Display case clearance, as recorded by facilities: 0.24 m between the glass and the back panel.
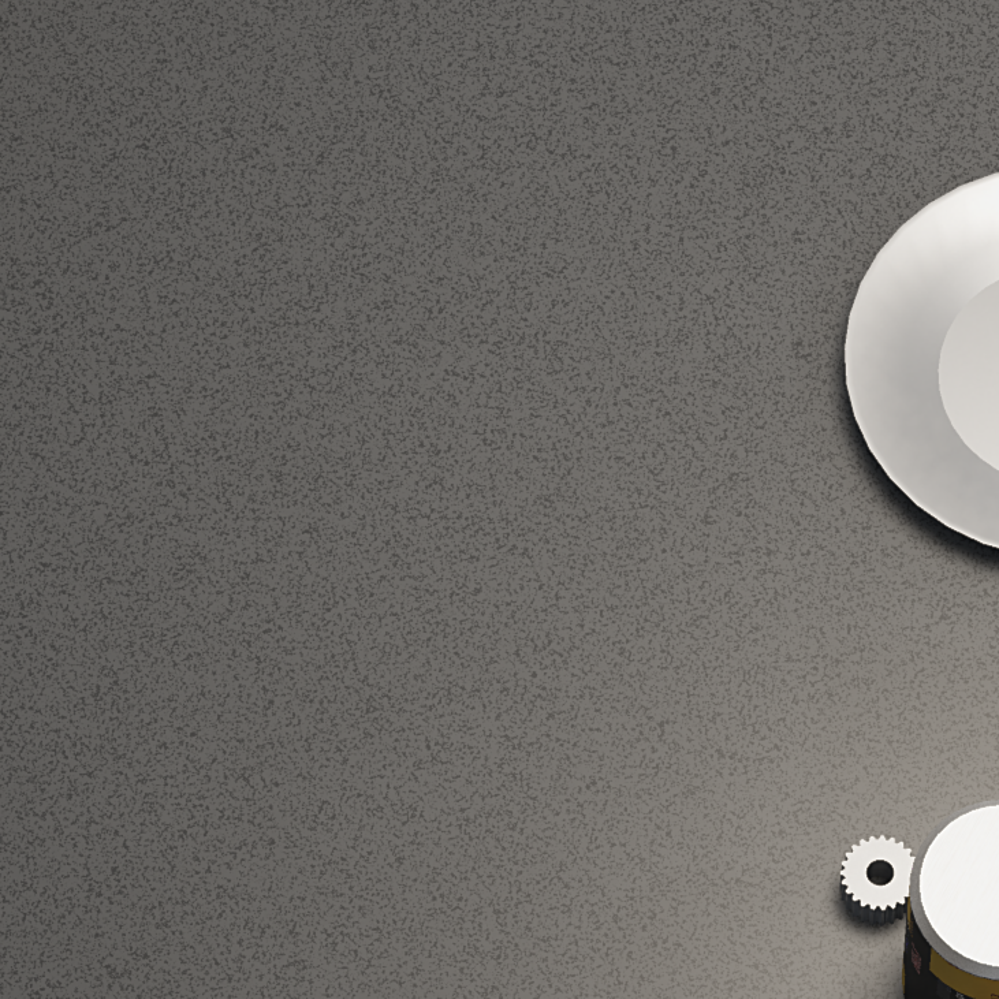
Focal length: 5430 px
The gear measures 0.03 m across.
